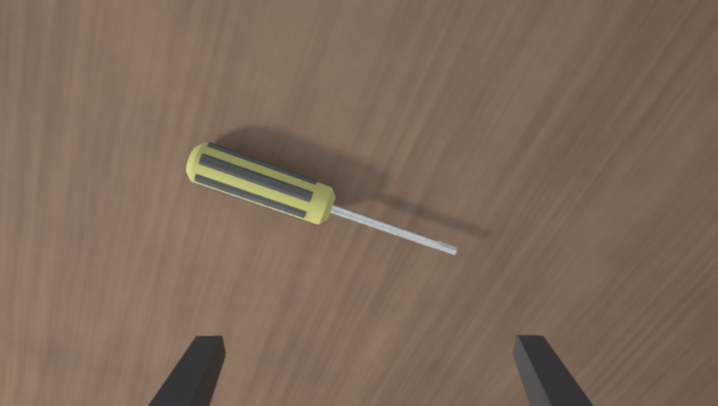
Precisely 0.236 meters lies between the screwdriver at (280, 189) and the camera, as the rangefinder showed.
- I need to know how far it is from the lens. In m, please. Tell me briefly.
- The answer is 0.236 meters.
